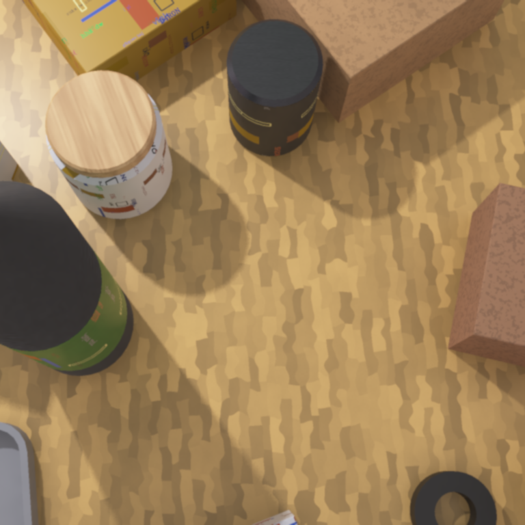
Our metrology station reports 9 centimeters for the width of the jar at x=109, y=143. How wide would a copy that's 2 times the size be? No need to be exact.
18 centimeters
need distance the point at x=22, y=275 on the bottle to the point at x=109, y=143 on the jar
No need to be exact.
21 centimeters
